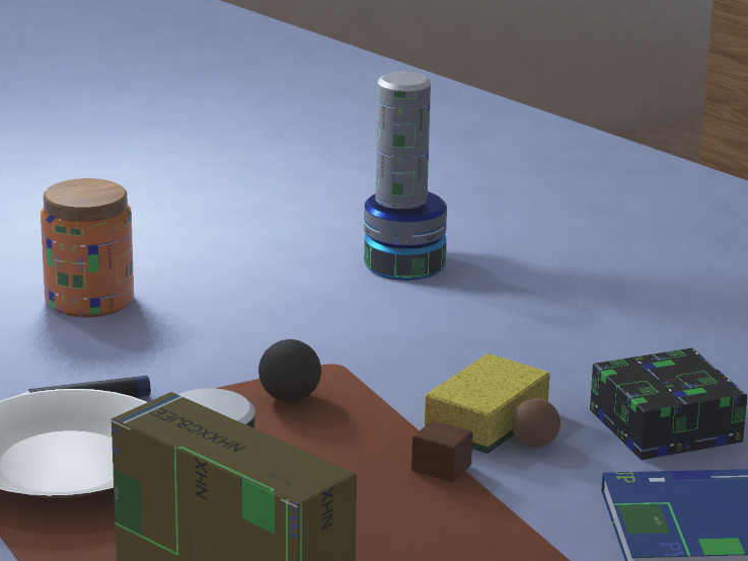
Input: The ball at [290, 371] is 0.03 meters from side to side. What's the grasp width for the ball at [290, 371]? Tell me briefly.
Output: 0.03 meters
